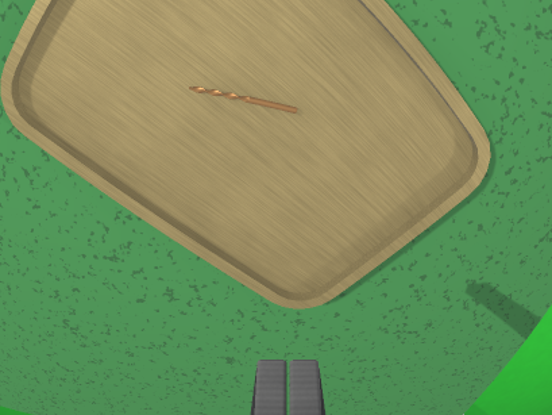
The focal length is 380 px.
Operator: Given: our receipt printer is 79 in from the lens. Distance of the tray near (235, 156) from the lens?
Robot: 7.5 in
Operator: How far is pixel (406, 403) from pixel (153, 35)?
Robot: 15.5 in
